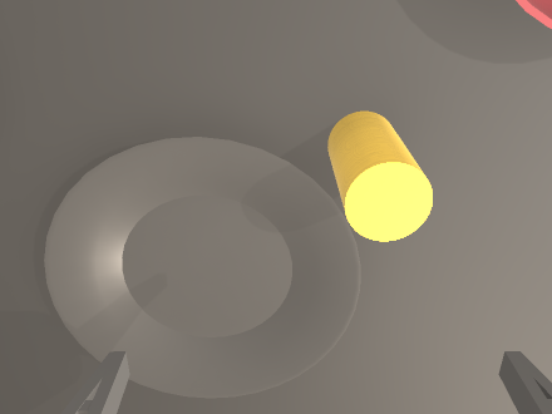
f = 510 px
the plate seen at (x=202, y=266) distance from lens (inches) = 12
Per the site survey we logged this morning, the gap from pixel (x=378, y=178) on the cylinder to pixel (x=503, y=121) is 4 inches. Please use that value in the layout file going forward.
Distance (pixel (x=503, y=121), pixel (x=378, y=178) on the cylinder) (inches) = 4
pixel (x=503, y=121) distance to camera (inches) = 10
